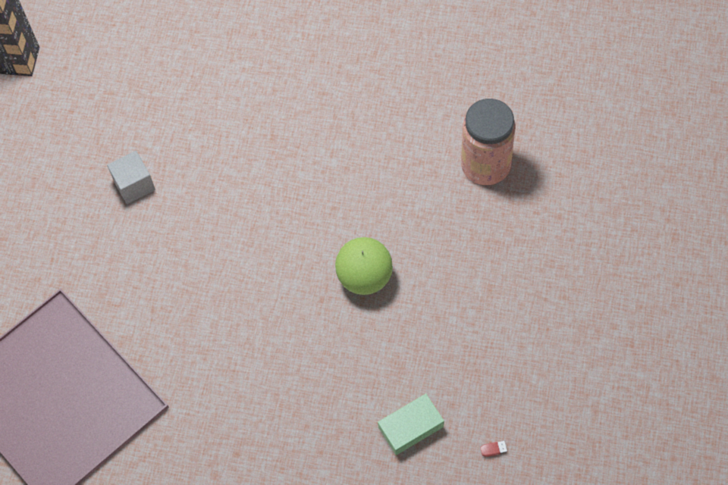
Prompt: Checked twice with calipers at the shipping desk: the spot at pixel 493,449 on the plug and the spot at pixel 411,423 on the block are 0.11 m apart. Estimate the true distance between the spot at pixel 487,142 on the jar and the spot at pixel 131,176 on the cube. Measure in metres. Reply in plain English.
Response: It comes to 0.5 m.

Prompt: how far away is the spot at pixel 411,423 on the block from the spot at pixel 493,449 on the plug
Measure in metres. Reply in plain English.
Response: It's 0.11 m.

